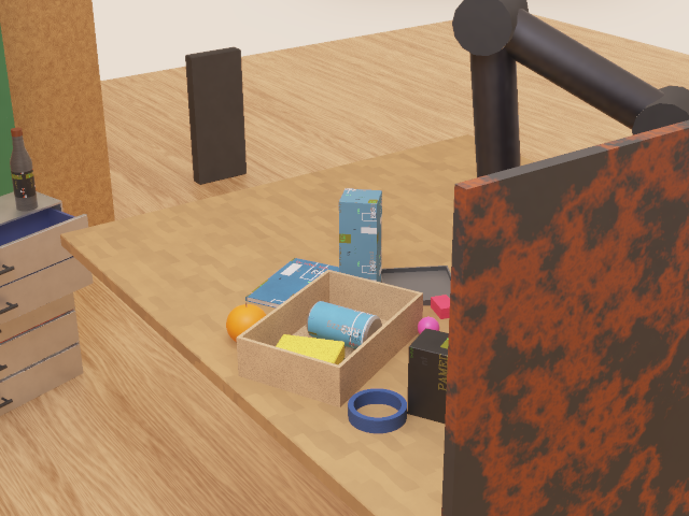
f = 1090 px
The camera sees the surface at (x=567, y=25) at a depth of 7.5 meters.
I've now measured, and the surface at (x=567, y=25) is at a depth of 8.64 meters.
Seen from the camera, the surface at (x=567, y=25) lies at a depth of 8.64 meters.
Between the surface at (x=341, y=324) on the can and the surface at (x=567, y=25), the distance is 6.98 meters.
